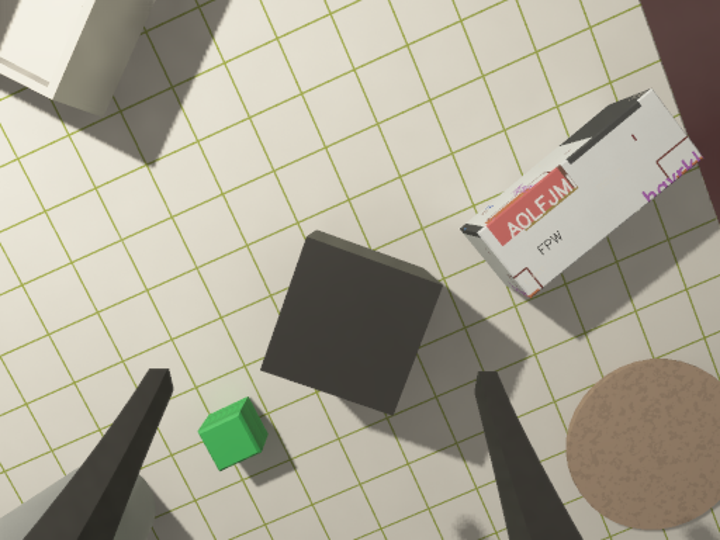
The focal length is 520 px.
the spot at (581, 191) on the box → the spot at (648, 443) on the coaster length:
153 millimetres
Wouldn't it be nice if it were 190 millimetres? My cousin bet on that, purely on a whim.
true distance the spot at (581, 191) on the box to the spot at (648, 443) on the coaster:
153 millimetres
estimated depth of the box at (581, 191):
232 millimetres
